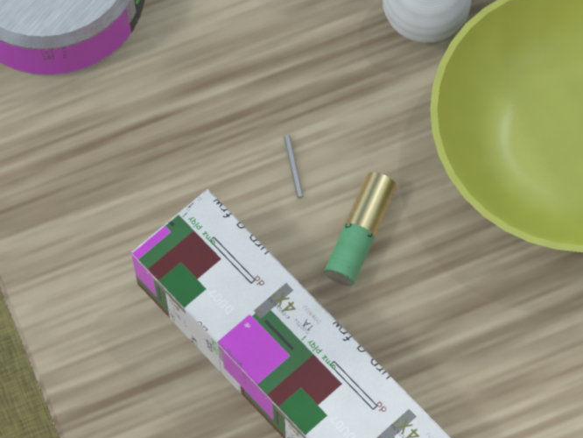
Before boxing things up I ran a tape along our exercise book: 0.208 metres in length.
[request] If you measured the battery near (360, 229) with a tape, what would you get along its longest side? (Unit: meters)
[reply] 0.052 metres.
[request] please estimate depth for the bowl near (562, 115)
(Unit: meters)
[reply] 1.05 metres.
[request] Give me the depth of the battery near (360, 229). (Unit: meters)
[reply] 1.017 metres.
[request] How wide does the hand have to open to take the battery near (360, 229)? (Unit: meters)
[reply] 0.014 metres.
